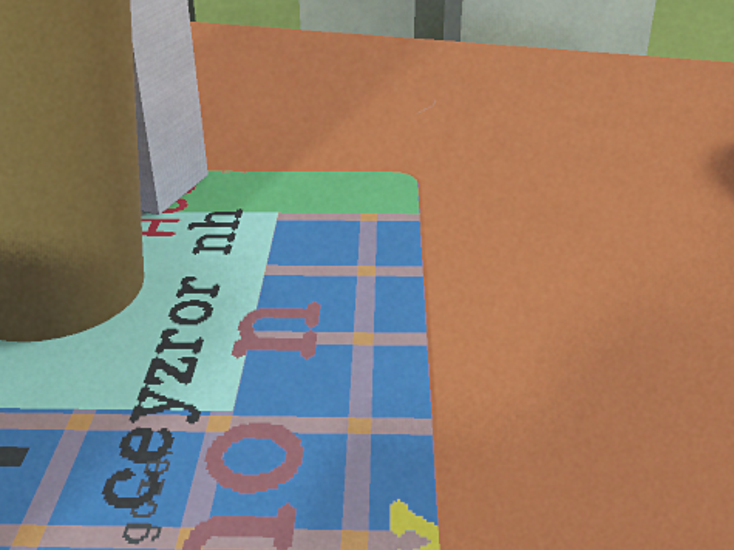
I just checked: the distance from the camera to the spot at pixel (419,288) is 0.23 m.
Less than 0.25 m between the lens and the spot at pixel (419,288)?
Yes
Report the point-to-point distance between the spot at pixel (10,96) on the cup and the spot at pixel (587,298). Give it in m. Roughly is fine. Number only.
0.15
